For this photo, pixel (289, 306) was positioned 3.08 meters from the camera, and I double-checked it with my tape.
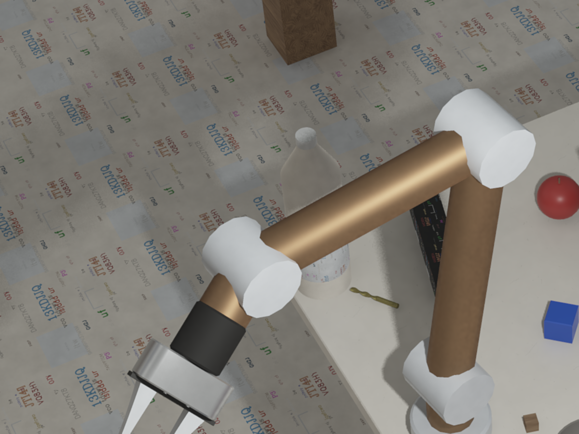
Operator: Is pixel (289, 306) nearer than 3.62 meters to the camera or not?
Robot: Yes.
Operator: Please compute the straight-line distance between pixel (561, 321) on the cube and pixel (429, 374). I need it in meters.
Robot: 0.2 meters.
